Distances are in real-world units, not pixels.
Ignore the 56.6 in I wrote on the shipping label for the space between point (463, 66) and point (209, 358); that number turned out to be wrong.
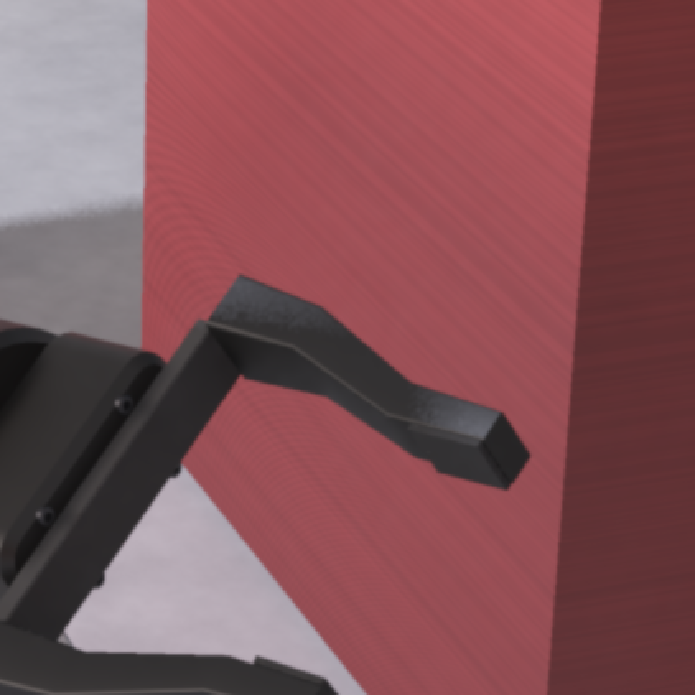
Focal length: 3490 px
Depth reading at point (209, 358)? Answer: Roughly 33 in
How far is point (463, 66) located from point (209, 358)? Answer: Roughly 44.2 in
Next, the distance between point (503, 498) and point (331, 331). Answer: Roughly 45.8 in
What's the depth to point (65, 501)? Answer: Roughly 32.2 in
